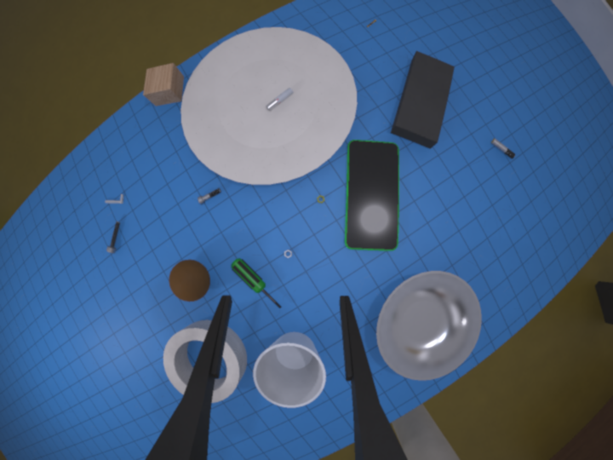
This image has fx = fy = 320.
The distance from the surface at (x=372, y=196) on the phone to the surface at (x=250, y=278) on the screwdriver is 19.5 cm.
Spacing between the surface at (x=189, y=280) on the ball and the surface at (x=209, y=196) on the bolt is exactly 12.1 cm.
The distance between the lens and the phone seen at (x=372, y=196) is 42 cm.
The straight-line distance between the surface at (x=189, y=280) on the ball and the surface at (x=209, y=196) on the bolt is 12.1 cm.
